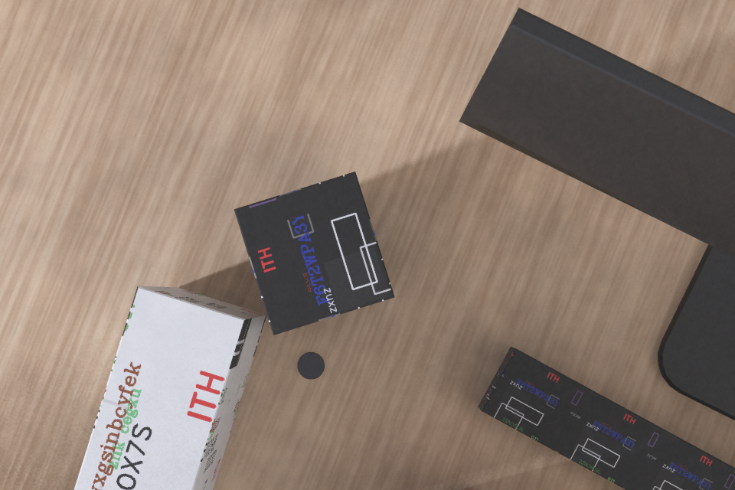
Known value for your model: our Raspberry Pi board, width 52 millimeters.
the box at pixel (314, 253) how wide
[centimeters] roughly 6.9 centimetres
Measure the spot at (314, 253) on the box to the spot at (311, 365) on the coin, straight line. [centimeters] roughly 21 centimetres
